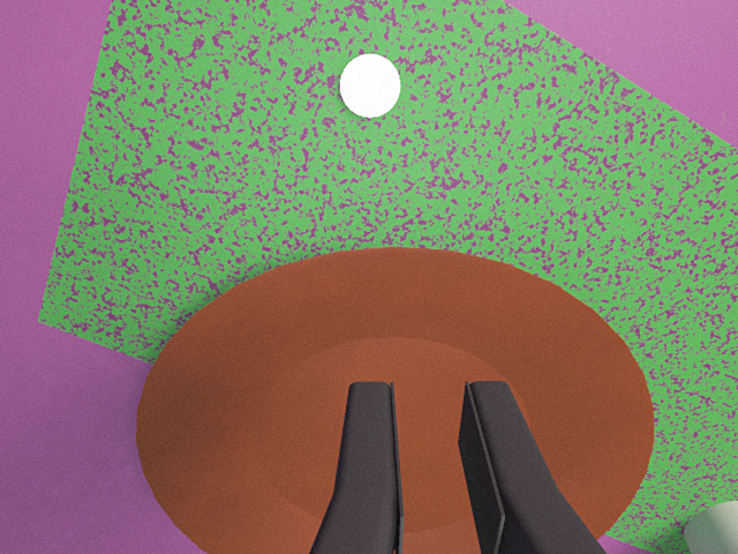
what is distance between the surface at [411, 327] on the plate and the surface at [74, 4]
About 6.8 inches.
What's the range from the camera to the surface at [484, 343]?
About 8.9 inches.
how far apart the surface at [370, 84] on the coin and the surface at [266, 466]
About 8 inches.
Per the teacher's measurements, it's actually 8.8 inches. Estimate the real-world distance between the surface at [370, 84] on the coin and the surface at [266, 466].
8.8 inches.
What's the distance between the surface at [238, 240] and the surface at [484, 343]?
About 5.1 inches.
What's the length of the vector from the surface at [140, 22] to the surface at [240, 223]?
About 3.4 inches.
